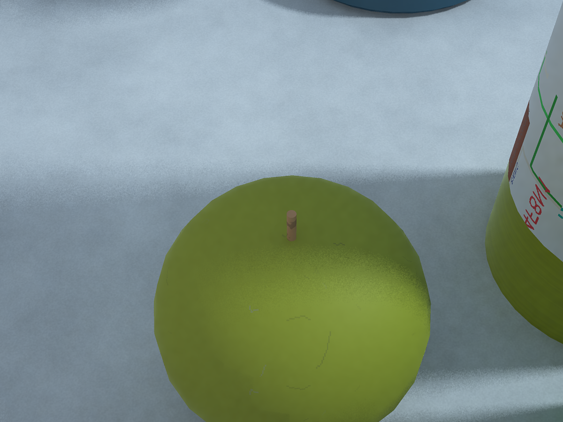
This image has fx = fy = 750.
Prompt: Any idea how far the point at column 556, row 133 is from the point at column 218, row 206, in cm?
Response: 9.9 centimetres.

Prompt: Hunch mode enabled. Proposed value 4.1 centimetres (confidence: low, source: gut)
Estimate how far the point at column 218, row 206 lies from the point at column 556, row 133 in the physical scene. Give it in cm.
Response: 9.9 centimetres.

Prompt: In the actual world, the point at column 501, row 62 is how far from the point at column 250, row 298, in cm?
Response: 21.8 centimetres.

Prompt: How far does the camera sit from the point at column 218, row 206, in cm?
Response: 21.5 centimetres.

